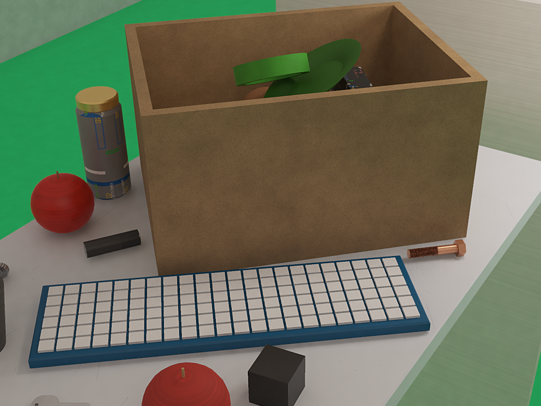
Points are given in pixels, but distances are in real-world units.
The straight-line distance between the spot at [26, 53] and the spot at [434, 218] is 355.1 cm.
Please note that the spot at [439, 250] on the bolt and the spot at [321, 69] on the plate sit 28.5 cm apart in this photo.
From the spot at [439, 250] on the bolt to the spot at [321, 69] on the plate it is 28.5 cm.
